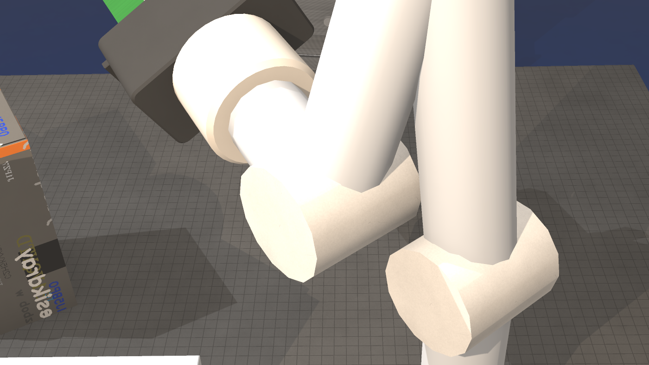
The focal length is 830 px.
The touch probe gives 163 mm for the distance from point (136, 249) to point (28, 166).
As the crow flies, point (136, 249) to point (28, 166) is 163 mm.
